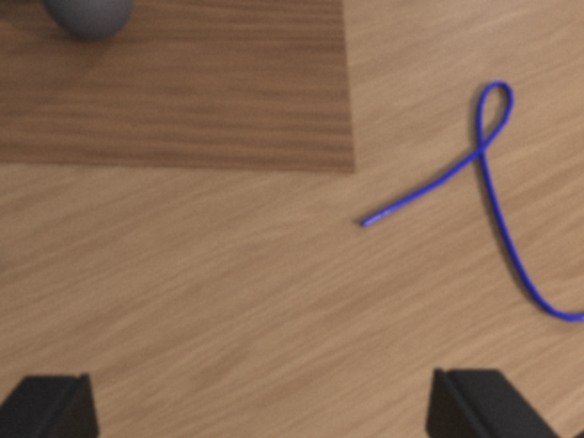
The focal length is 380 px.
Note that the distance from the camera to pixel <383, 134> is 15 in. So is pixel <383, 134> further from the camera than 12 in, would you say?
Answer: yes
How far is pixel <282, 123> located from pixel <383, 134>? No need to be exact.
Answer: about 4 in
